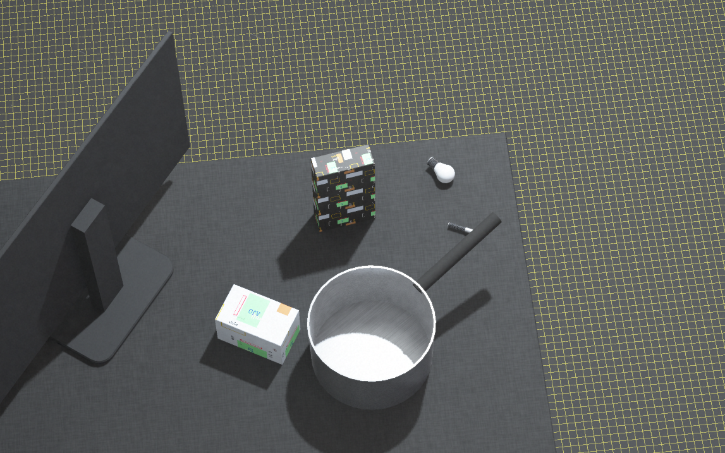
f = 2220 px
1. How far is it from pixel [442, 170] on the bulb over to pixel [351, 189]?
19 cm.
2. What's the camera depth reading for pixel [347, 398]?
349 cm.
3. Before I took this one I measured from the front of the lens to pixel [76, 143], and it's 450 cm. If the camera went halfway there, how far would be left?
225 cm.
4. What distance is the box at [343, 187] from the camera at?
342 cm.
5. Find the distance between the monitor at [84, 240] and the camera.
324 cm.
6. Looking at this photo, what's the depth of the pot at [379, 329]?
343 cm.
